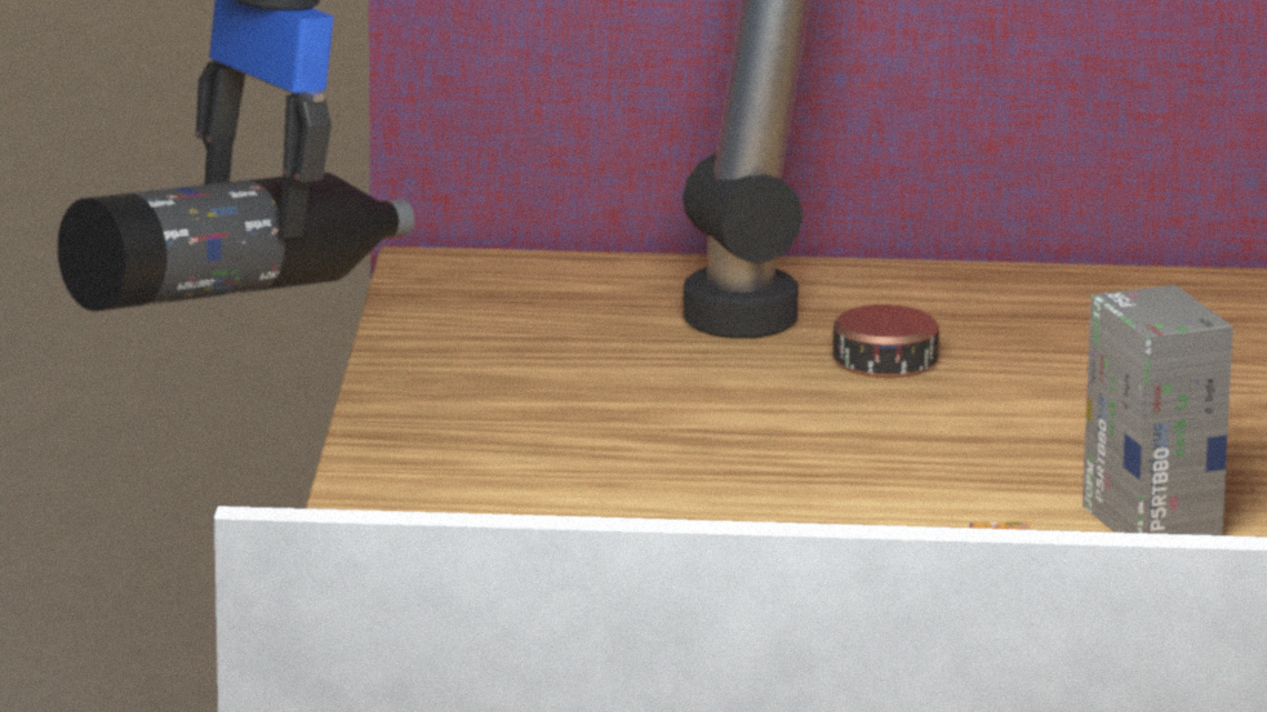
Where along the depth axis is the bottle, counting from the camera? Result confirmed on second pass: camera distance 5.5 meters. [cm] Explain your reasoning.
Distance = 550.0 cm (given)
No estimate is needed, so the answer is 550.0 cm.
